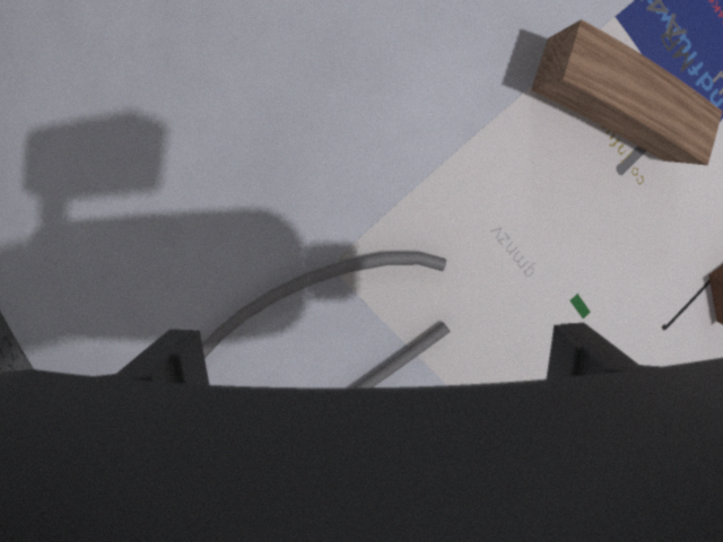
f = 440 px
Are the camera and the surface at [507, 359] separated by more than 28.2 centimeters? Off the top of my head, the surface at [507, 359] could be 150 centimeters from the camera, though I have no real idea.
No

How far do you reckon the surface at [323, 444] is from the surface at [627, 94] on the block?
Approximately 20.3 centimeters

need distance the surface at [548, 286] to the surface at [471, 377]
Approximately 6.8 centimeters

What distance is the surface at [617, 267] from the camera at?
Approximately 22.6 centimeters

